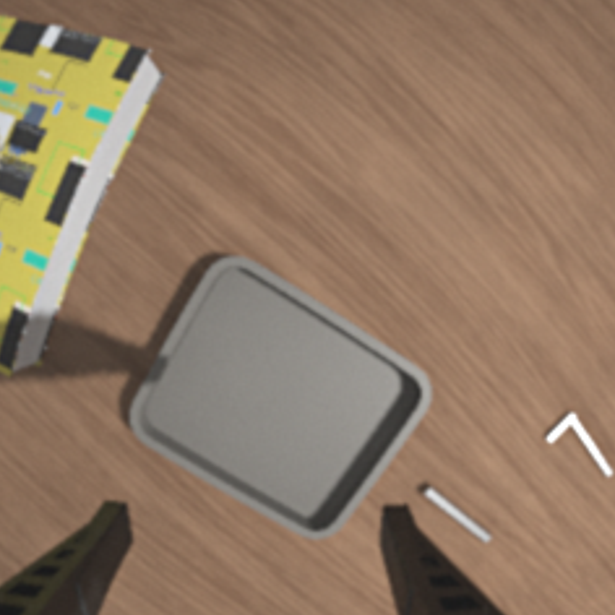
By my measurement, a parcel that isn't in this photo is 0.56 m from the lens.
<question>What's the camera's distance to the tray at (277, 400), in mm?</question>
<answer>Roughly 259 millimetres from the viewpoint.</answer>
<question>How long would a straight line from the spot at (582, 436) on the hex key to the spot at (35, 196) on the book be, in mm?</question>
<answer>About 335 millimetres, straight-line.</answer>
